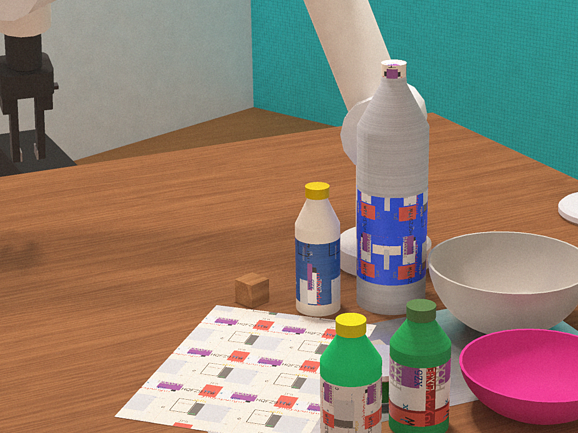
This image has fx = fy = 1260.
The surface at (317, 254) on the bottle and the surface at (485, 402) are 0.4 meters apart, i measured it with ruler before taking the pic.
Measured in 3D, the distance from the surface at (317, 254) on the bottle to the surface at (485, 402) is 0.4 meters.
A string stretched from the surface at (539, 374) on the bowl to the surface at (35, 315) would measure 0.76 meters.
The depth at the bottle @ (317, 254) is 1.87 meters.
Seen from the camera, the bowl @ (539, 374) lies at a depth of 1.69 meters.
